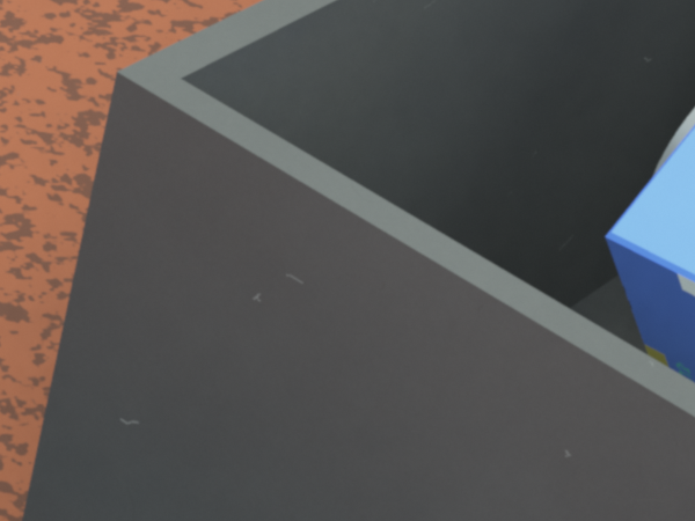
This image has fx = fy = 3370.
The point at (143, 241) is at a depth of 50.8 centimetres.
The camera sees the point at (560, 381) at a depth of 47 centimetres.
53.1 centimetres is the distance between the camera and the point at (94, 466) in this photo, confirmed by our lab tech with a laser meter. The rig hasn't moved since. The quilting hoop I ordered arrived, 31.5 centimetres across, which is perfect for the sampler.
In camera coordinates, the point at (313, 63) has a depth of 53.4 centimetres.
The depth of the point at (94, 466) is 53.1 centimetres.
